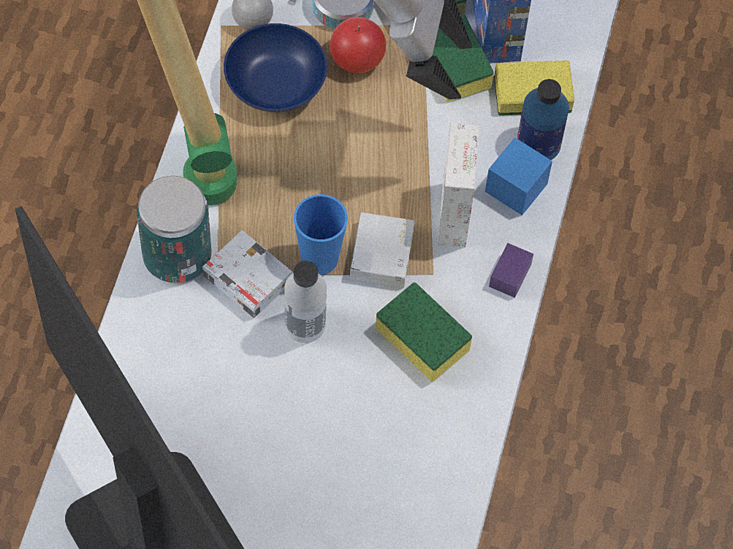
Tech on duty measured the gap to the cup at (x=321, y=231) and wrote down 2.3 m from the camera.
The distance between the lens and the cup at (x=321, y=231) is 2.3 m.
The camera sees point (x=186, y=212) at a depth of 2.21 m.
